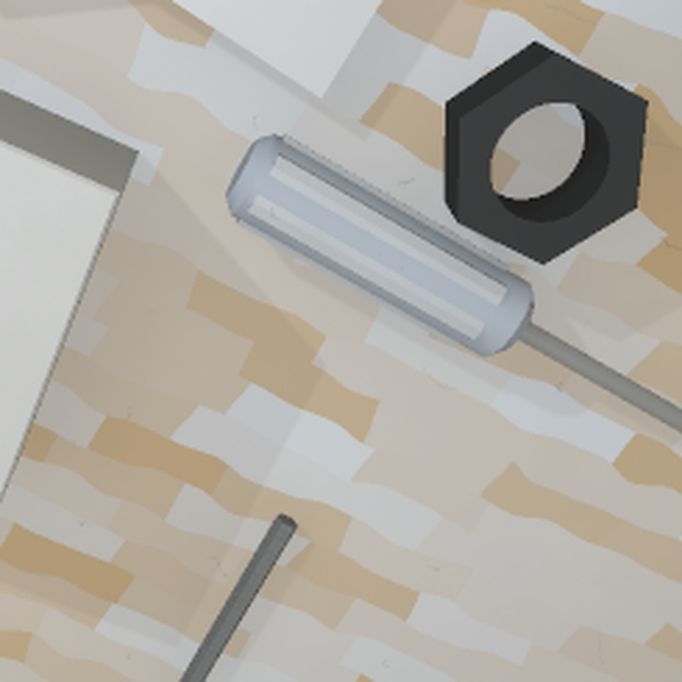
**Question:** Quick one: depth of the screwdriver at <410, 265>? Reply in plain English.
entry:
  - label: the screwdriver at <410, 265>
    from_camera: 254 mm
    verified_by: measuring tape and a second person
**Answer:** That's given as 254 mm.

